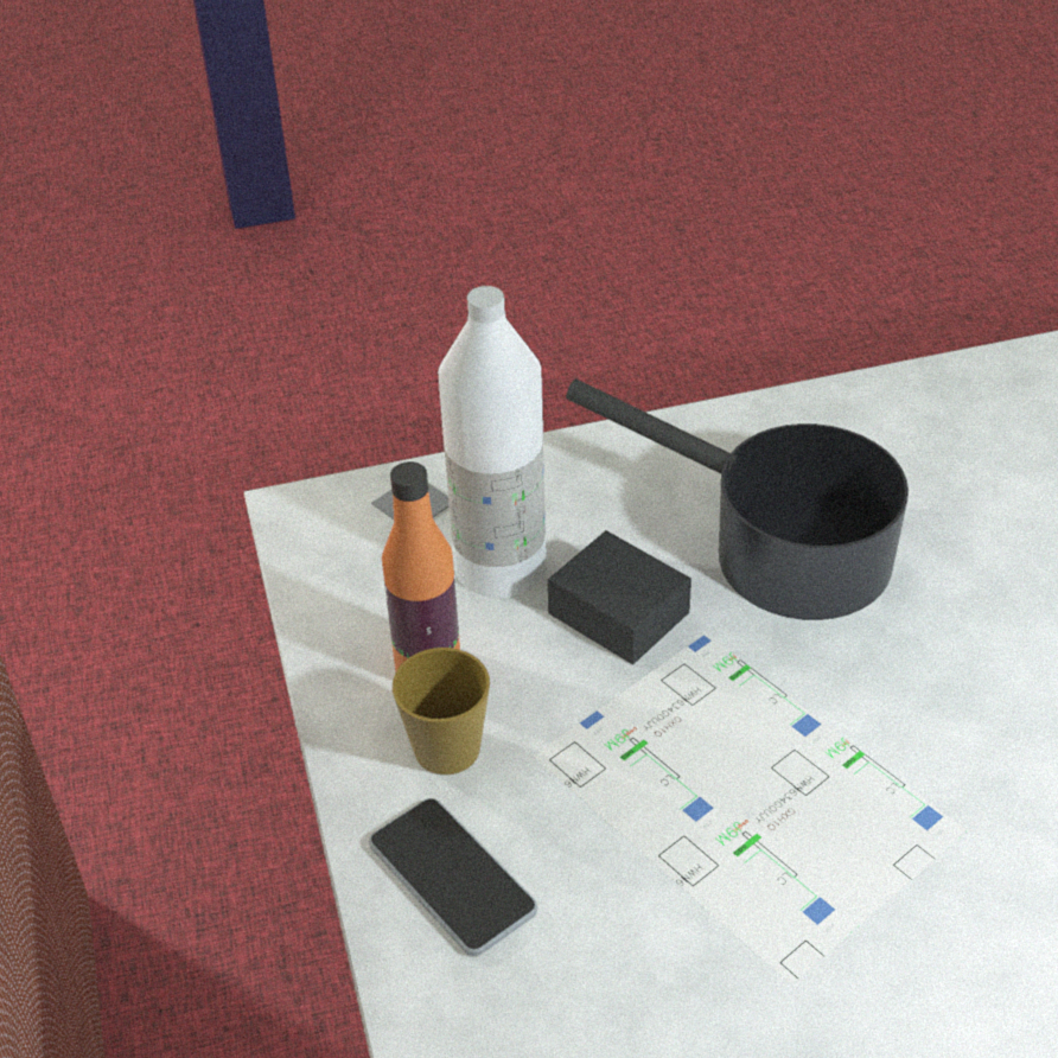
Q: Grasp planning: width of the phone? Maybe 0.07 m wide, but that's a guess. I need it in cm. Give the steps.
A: Distance ≈ 132.9 cm
Edge pixels: (421, 904), (484, 846)
Apparent size = sqrt((484 - 421)^2 + (904 - 846)^2) = 86 px
Focal length ≈ 1670 px
Real size = distance * apparent size / focal length = 132.9 * 86 / 1670 = 6.8 cm
